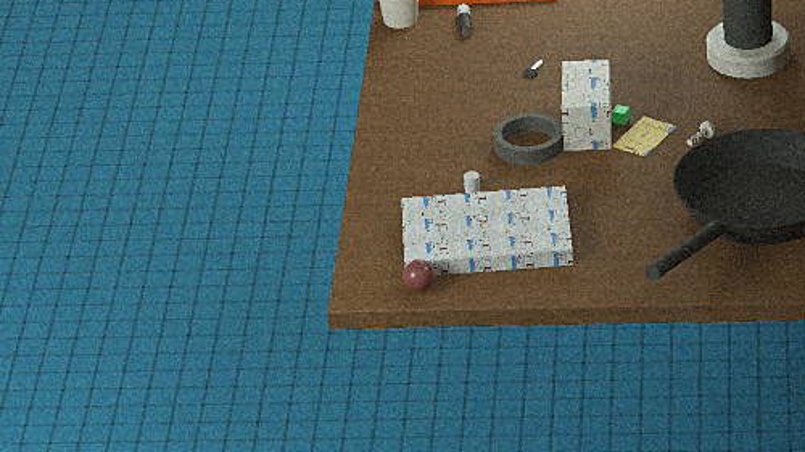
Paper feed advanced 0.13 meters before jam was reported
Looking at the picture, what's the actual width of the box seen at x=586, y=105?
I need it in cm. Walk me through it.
Distance ≈ 512.8 cm
Edges: (562, 105), (610, 105)
Apparent size = 610 − 562 = 48 px
Focal length ≈ 3710 px
Real size = distance × apparent size / focal length = 512.8 × 48 / 3710 = 6.6 cm
